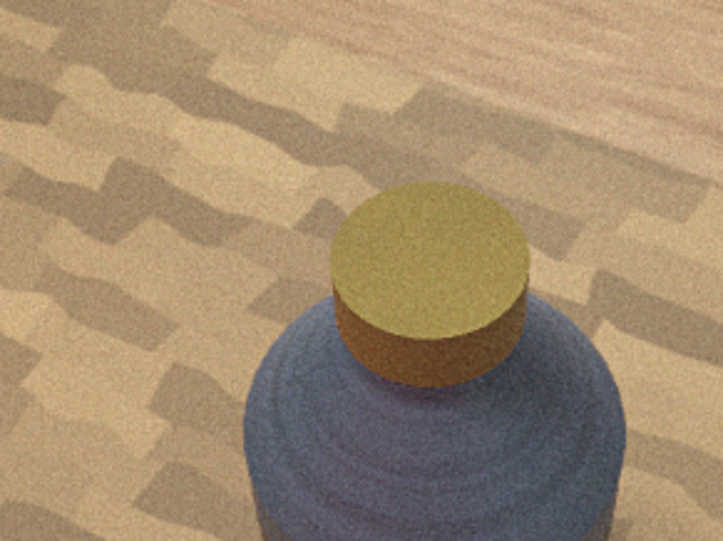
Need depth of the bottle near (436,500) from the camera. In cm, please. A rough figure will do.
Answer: 24 centimetres
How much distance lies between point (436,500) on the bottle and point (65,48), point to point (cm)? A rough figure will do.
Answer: 29 centimetres
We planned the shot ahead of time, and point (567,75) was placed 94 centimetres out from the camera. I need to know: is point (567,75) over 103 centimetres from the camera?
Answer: no
